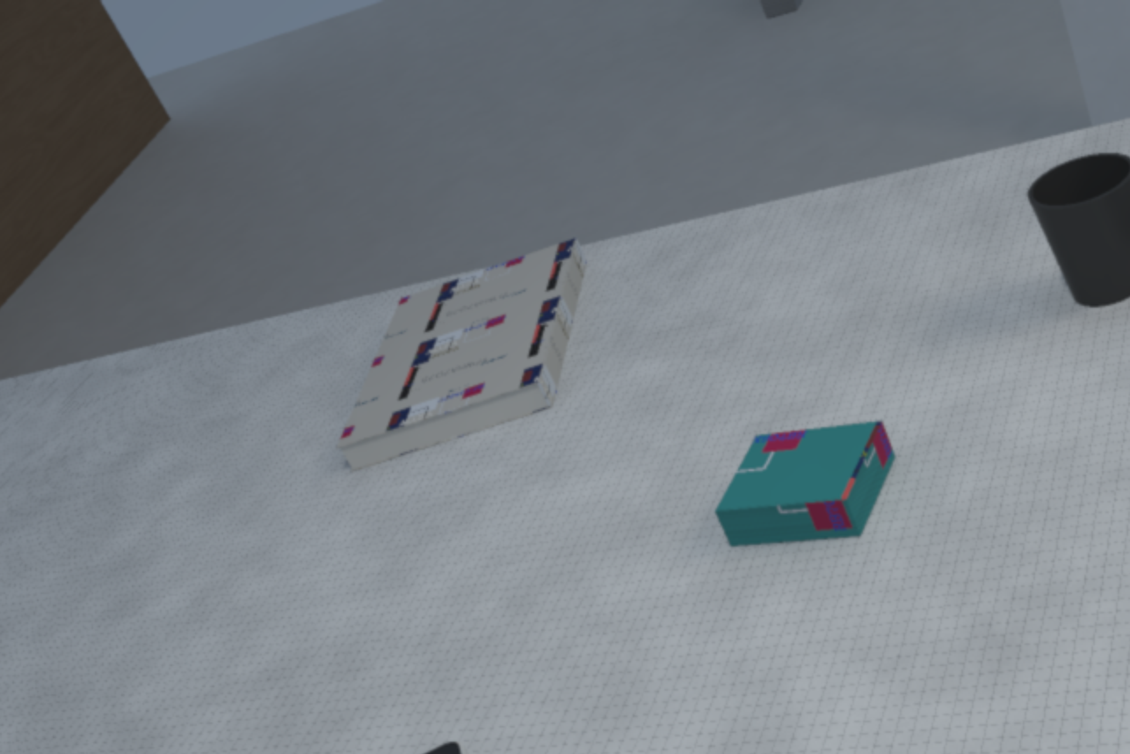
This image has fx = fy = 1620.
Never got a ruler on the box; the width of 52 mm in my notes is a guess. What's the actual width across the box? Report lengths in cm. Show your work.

Depth ≈ 93.4 cm
Endpoints: (724, 494), (887, 476)
Span in the image = √((887 - 724)² + (494 - 476)²) = 164 px
True span = depth × span in the image / focal length = 93.4 × 164 / 1620 = 9.5 cm
